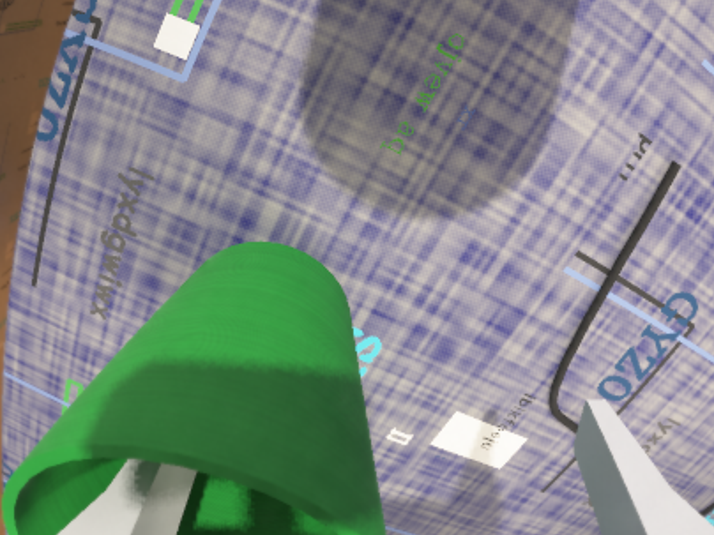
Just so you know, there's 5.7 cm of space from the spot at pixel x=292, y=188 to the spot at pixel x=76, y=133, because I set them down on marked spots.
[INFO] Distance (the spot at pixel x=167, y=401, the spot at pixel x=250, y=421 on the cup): 1.1 cm.
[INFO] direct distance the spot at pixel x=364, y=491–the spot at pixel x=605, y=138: 9.7 cm.
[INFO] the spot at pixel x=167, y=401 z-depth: 6.6 cm.
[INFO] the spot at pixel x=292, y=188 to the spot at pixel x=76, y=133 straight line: 5.7 cm.
